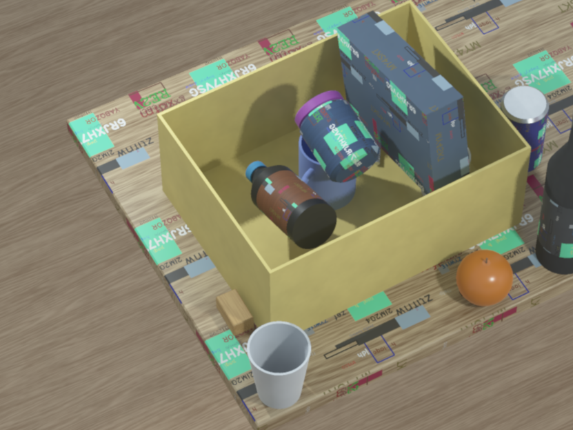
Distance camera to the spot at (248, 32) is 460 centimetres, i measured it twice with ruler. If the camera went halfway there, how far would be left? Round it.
230 centimetres
